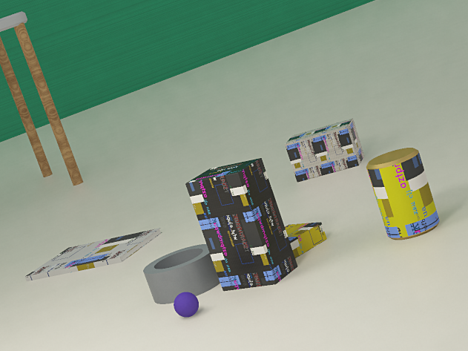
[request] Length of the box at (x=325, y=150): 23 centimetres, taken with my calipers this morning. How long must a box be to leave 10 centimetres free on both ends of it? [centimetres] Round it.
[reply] 43
